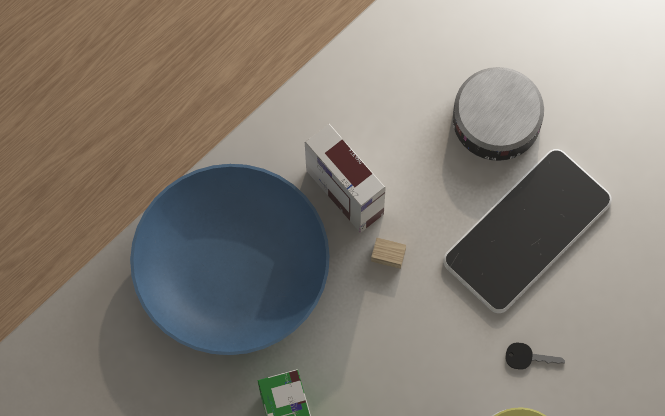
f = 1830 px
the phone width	0.08 m.
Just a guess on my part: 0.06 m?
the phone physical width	0.08 m.
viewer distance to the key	1.68 m.
